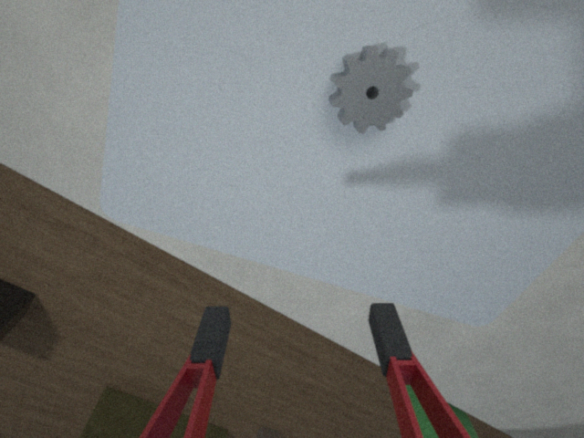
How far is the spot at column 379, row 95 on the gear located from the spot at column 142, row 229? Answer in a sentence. Between the spot at column 379, row 95 on the gear and the spot at column 142, row 229, the distance is 213 mm.
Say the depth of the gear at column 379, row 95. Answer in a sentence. Along the camera's viewing axis, the gear at column 379, row 95 is 195 mm out.
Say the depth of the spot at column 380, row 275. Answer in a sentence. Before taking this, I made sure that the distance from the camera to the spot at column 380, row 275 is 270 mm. Along the camera's viewing axis, the spot at column 380, row 275 is 270 mm out.
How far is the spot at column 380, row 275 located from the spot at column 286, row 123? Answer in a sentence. The segment joining the spot at column 380, row 275 and the spot at column 286, row 123 has a length of 154 mm.
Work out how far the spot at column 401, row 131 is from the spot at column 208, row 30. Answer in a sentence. Taking depth into account, the spot at column 401, row 131 and the spot at column 208, row 30 are 134 mm apart.
